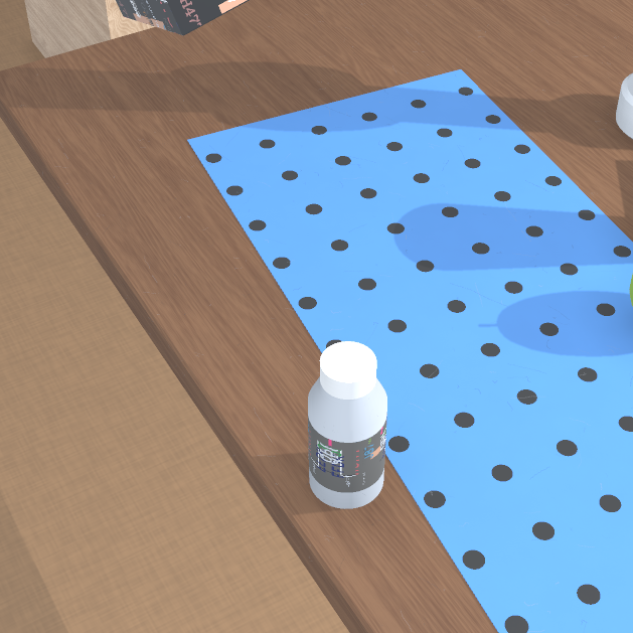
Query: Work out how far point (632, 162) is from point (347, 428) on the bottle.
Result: Just about 40.3 centimeters.
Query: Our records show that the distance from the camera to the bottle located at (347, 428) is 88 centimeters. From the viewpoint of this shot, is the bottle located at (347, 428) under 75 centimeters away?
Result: No
